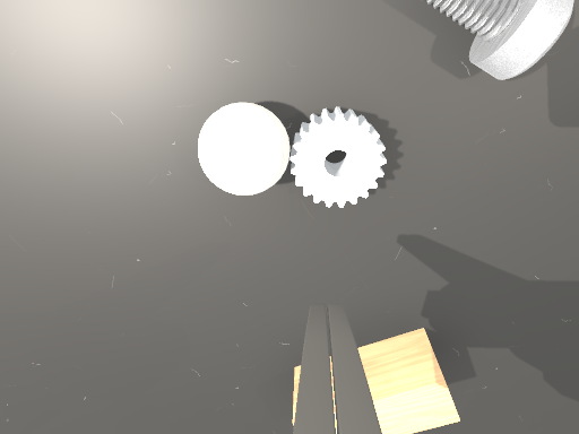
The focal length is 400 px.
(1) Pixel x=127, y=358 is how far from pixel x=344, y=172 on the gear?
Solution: 197 millimeters.
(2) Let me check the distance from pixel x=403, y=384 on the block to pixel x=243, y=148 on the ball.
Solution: 156 millimeters.
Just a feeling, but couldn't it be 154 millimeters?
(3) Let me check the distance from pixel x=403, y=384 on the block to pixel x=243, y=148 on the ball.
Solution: 156 millimeters.
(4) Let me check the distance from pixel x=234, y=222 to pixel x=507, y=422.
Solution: 238 millimeters.
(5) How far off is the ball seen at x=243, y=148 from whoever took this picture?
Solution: 168 millimeters.
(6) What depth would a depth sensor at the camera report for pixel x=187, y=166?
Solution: 216 millimeters.
